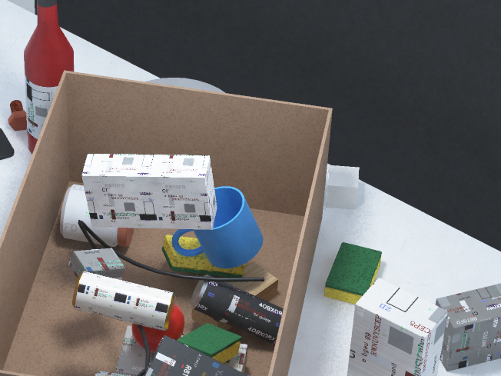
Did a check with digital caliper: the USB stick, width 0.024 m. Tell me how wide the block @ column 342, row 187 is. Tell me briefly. Somewhere near 0.05 m.
